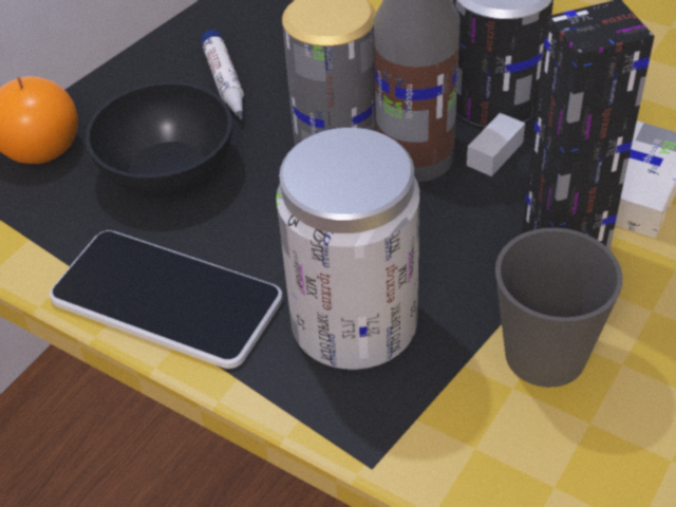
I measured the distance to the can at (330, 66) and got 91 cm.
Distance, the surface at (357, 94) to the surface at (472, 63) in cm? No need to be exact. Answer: 12 cm
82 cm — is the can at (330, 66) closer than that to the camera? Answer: No
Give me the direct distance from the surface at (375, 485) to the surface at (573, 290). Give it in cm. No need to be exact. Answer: 22 cm
